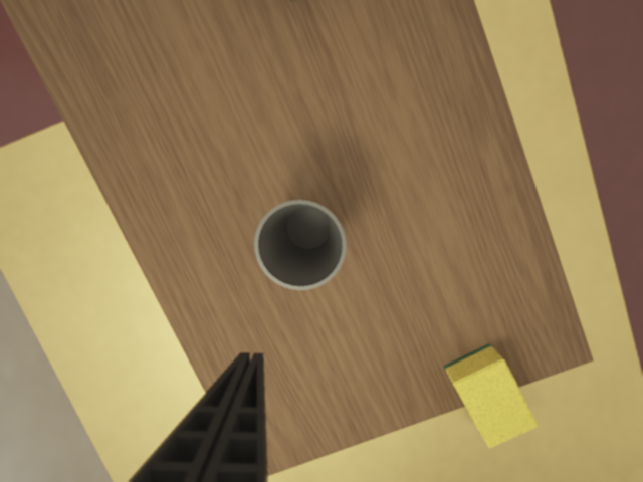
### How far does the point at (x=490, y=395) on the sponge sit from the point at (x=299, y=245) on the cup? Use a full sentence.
The distance from the point at (x=299, y=245) on the cup to the point at (x=490, y=395) on the sponge is 25cm.

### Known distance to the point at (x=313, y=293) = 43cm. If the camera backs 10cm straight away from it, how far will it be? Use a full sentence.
It works out to 53cm.

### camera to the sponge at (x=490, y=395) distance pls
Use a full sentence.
Along the camera's viewing axis, the sponge at (x=490, y=395) is 40.3cm out.

